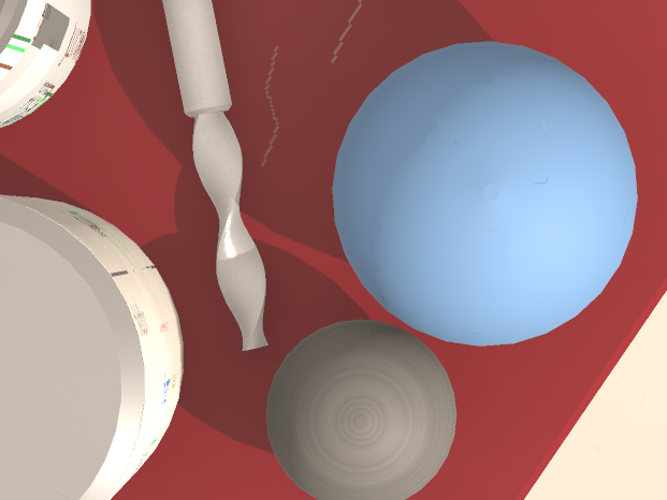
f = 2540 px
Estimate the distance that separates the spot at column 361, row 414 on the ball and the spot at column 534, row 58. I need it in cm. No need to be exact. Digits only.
9

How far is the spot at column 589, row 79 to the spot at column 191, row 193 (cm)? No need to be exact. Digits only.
10

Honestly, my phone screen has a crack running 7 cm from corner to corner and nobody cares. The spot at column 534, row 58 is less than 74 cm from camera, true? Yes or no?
yes

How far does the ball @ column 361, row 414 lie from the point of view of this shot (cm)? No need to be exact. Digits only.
55

